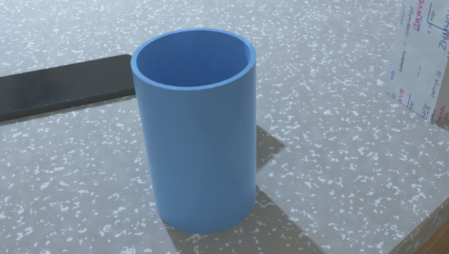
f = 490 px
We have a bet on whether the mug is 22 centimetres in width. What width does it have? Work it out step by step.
Distance: about 29.5 cm
Endpoints: (142, 130), (256, 130)
Apparent size = 256 - 142 = 114 px
Actual size = distance * apparent size / focal length = 29.5 * 114 / 490 = 6.9 cm
